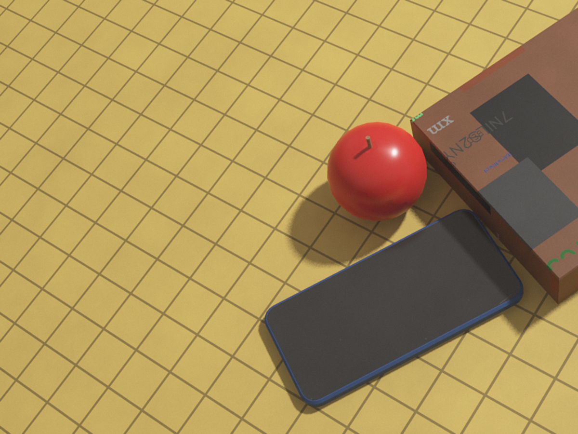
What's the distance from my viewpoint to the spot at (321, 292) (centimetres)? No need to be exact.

61 centimeters

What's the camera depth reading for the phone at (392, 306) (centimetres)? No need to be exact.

60 centimeters

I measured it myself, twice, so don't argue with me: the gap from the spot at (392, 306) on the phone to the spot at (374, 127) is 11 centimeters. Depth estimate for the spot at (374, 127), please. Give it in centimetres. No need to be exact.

61 centimeters

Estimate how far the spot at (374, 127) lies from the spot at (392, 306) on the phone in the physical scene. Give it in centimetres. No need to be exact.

11 centimeters

